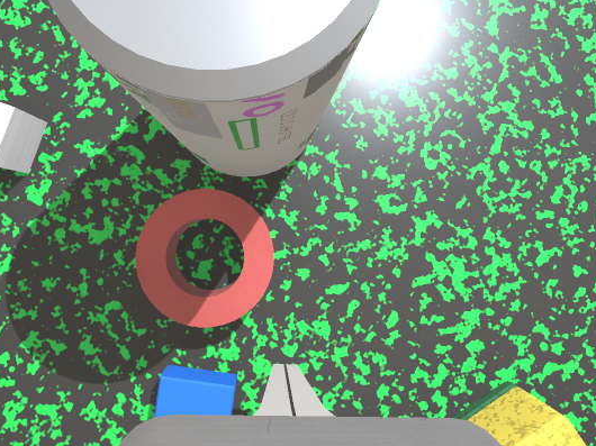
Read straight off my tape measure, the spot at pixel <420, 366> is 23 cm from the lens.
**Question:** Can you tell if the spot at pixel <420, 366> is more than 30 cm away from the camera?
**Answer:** no

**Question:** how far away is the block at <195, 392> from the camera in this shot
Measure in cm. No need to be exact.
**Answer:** approx. 20 cm

